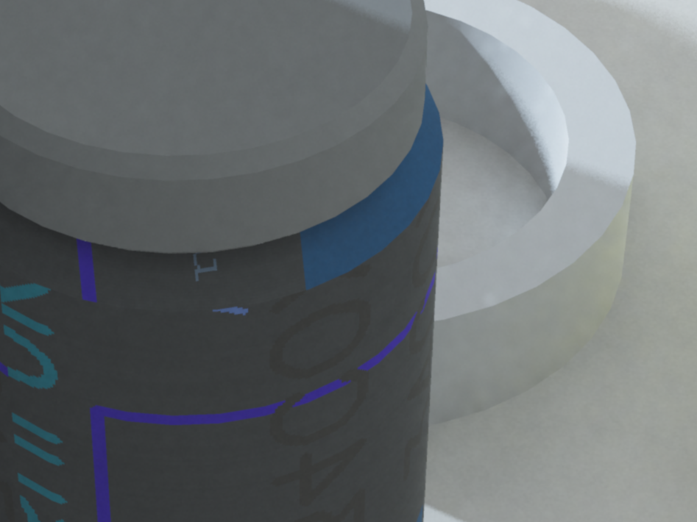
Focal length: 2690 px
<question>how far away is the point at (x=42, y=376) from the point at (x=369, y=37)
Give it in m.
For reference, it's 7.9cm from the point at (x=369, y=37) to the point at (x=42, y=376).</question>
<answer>0.079 meters</answer>
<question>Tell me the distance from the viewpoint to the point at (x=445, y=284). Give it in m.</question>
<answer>0.601 meters</answer>
